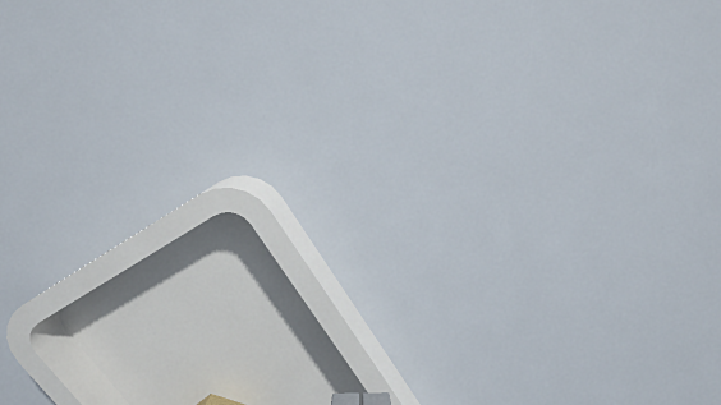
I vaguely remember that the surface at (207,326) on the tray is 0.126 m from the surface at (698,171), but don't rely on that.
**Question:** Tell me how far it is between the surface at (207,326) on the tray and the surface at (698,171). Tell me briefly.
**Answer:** Roughly 0.167 m.

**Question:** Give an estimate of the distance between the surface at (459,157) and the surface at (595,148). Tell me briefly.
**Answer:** Estimated: 0.042 m.

